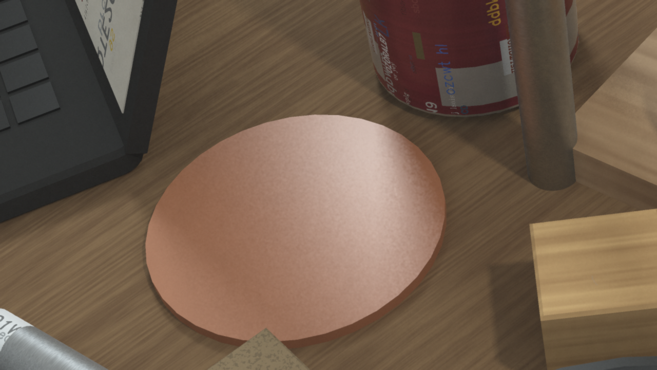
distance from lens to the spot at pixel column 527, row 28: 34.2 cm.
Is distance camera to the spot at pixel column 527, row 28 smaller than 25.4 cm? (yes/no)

no

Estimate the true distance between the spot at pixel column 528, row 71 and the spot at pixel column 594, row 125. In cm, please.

3.2 cm

